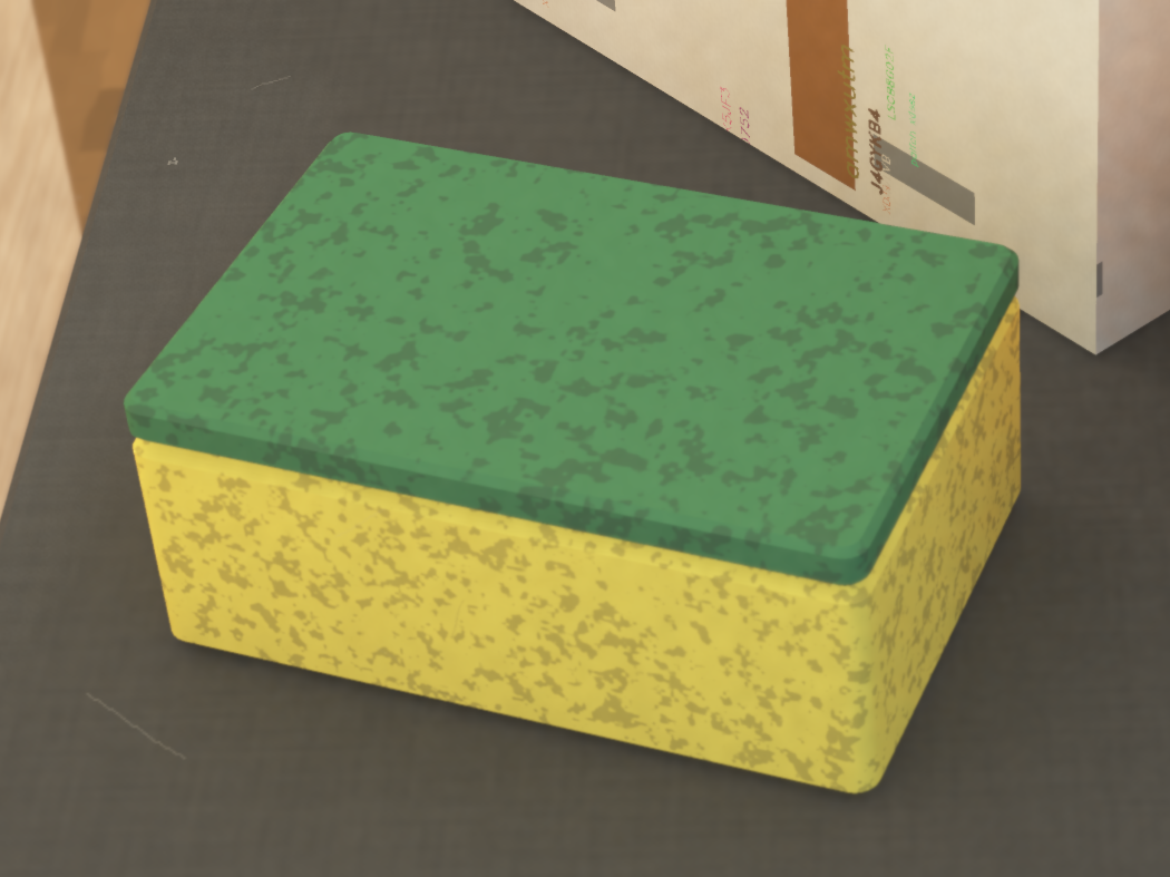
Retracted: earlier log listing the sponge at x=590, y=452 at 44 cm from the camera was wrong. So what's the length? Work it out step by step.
Depth: about 44.7 cm
Opposite edges: (166, 345), (997, 535)
Apparent size = sqrt((997 - 166)^2 + (535 - 345)^2) = 852 px
Focal length: about 3530 px
Real size = depth * apparent size / focal length = 44.7 * 852 / 3530 = 10.8 cm
